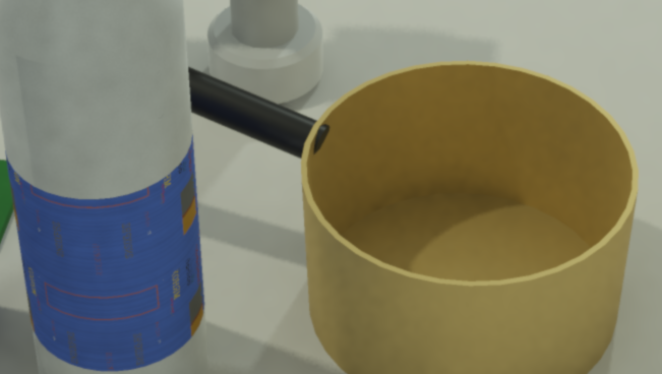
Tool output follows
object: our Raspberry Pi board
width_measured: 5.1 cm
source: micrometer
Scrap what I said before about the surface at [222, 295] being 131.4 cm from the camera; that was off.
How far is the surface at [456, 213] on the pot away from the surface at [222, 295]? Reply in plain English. Between the surface at [456, 213] on the pot and the surface at [222, 295], the distance is 14.1 cm.
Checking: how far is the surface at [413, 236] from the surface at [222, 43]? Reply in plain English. Measured point to point, the surface at [413, 236] and the surface at [222, 43] are 17.5 cm apart.
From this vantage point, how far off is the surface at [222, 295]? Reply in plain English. The distance between the lens and the surface at [222, 295] is 110.4 cm.
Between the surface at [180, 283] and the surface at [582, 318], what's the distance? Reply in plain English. Going straight from the surface at [180, 283] to the surface at [582, 318] covers 20 cm.
